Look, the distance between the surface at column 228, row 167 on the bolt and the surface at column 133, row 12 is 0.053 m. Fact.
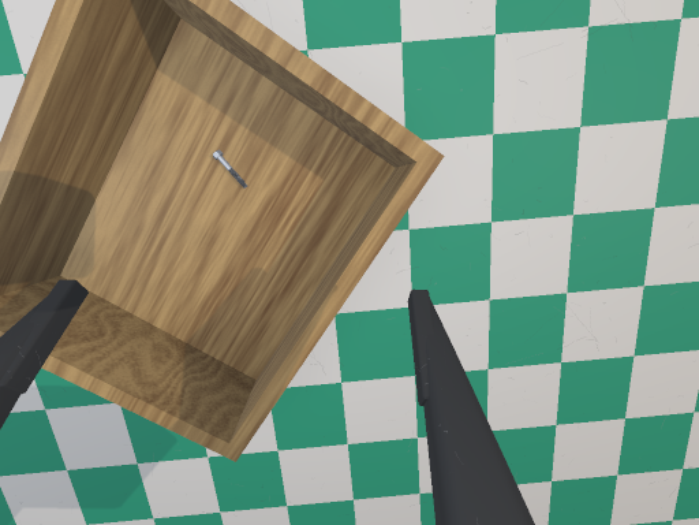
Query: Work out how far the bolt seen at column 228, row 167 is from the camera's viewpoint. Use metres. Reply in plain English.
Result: That's 0.132 m.
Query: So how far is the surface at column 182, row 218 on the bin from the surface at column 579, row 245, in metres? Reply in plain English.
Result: It comes to 0.178 m.
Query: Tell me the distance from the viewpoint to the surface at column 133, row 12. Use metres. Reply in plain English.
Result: The camera is 0.102 m from the surface at column 133, row 12.
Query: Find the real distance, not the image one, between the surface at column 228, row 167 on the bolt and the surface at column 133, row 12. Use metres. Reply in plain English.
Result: You said it's 0.053 m.
